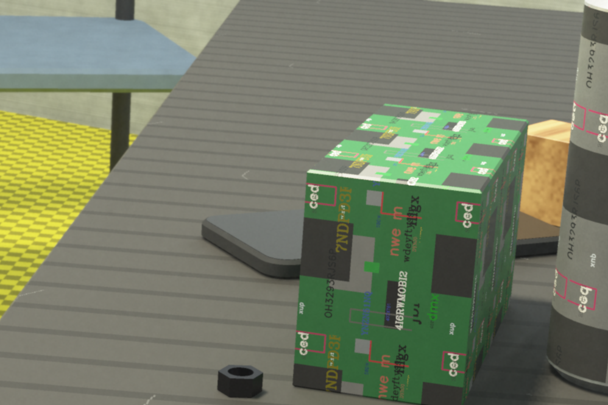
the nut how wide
Close to 14 mm.

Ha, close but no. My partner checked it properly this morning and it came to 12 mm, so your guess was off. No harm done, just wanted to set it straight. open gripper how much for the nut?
12 mm

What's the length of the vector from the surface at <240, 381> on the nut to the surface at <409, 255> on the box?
57 mm

